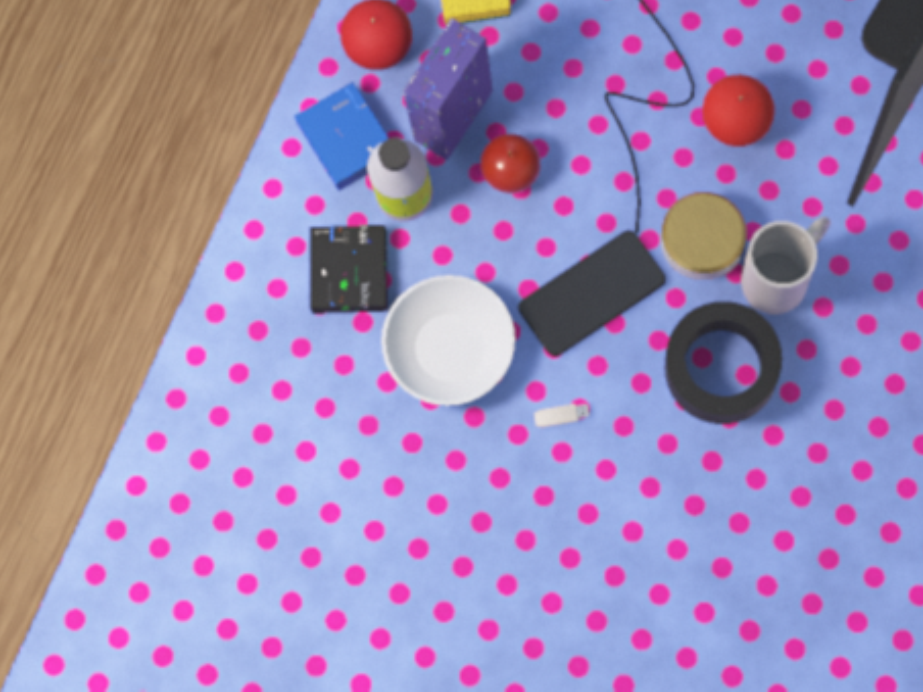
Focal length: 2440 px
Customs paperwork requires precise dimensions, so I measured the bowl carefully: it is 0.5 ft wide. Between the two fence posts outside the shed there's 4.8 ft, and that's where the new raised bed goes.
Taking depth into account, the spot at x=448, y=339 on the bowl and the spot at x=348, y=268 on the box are 0.5 ft apart.
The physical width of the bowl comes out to 0.5 ft.
